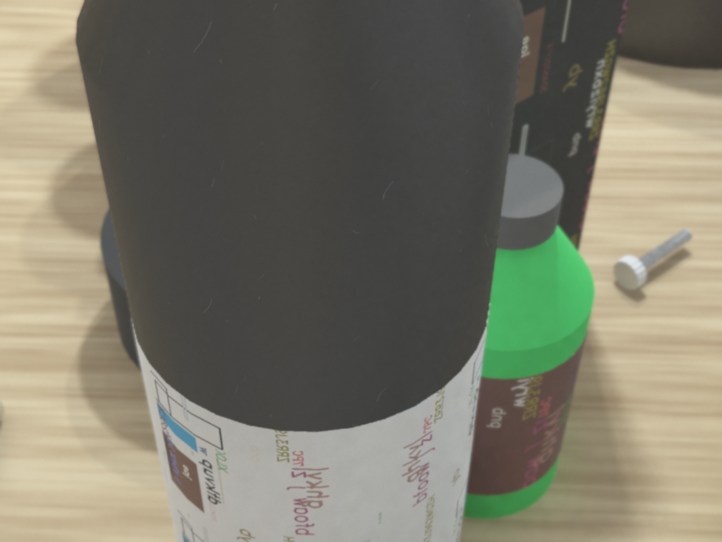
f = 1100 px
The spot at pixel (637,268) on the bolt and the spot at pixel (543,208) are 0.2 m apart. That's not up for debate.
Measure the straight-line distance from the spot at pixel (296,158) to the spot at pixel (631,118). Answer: 0.503 m
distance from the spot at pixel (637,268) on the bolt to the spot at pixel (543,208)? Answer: 0.2 m
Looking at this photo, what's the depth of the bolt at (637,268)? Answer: 0.569 m
